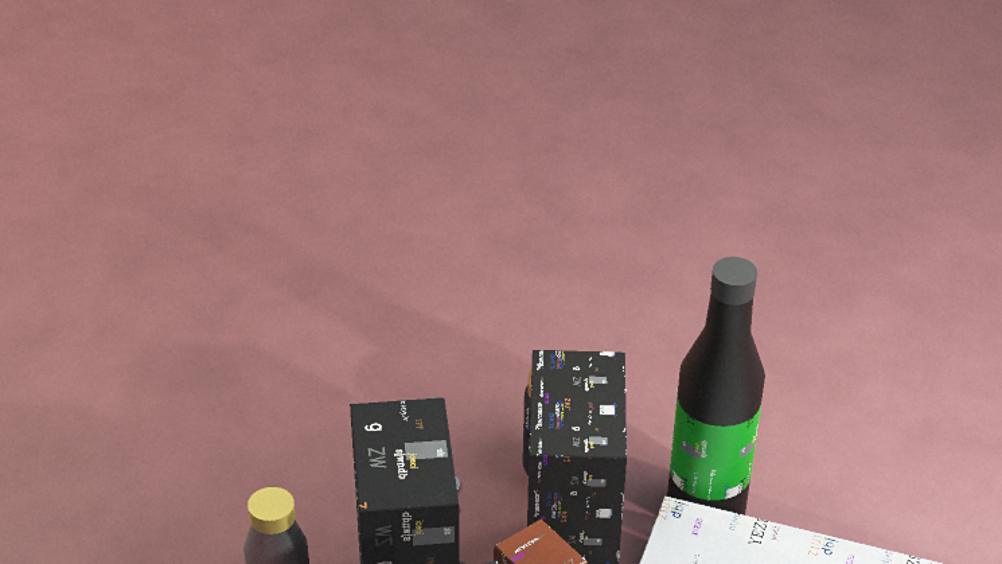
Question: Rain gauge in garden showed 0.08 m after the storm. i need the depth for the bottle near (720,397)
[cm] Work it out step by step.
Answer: Actual size ≈ 5.8 cm
Edge pixels: (680, 377), (762, 389)
Size in pixels = sqrt((762 - 680)^2 + (389 - 377)^2) = 83 px
Focal length ≈ 1960 px
Depth = focal length * actual size / size in pixels = 1960 * 5.8 / 83 = 137.0 cm
